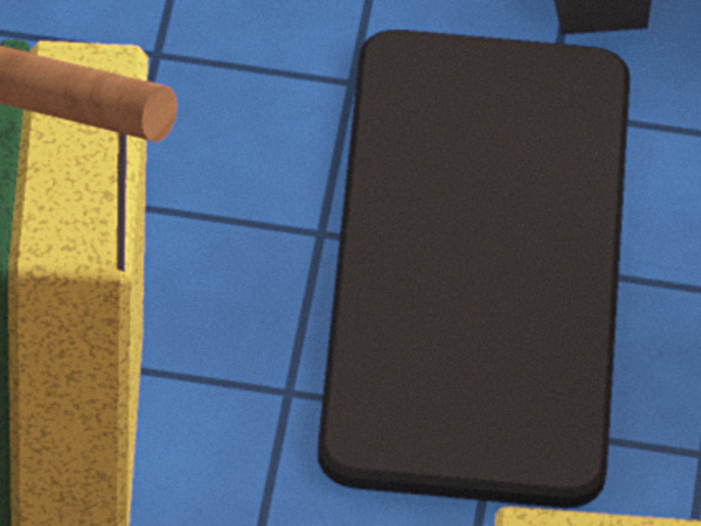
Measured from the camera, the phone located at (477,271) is 1.38 meters away.
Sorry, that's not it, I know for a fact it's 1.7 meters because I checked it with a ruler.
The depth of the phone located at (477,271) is 1.7 meters.
